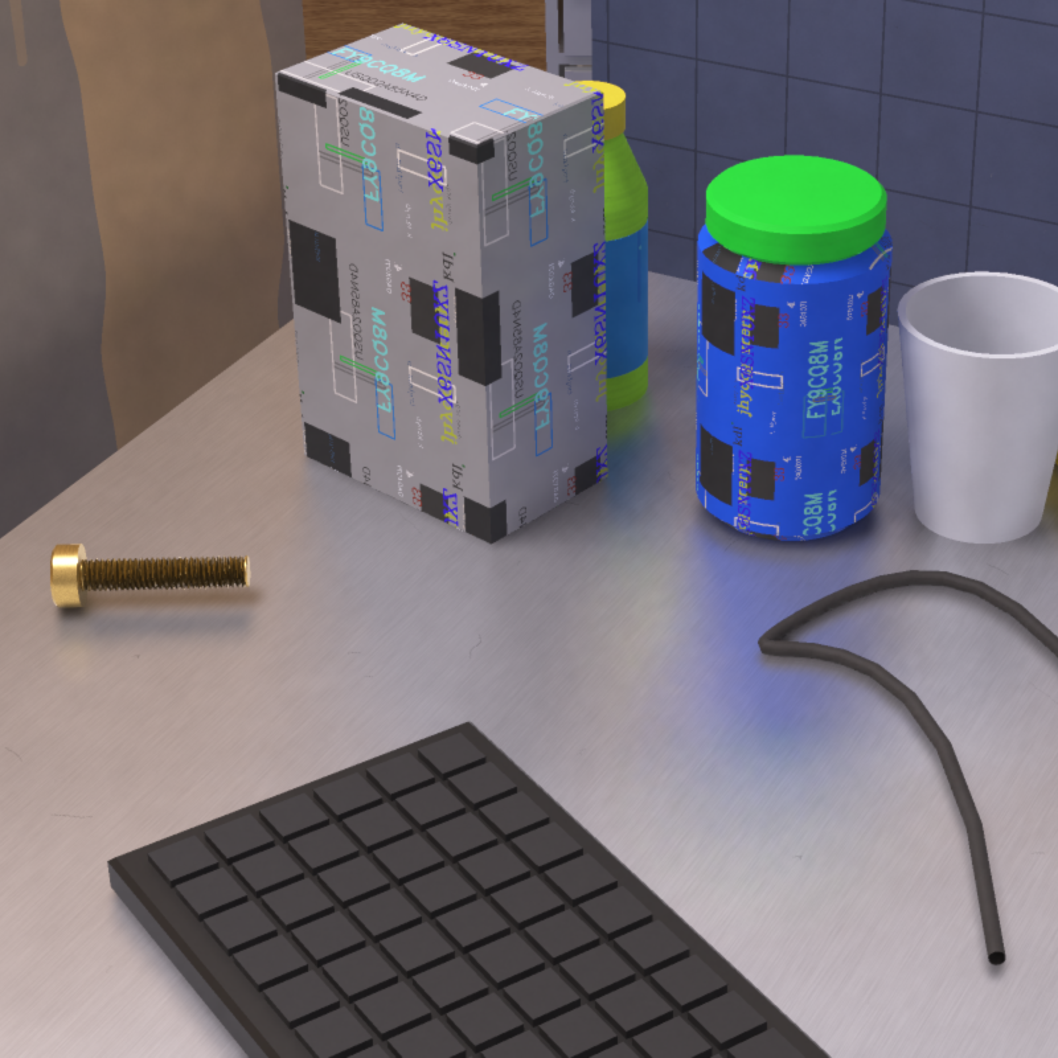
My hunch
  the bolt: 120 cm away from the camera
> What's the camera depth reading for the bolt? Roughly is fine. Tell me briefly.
Somewhere near 97 cm.
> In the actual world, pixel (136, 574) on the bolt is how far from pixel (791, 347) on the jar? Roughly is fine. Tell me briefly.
Around 25 cm, point to point.
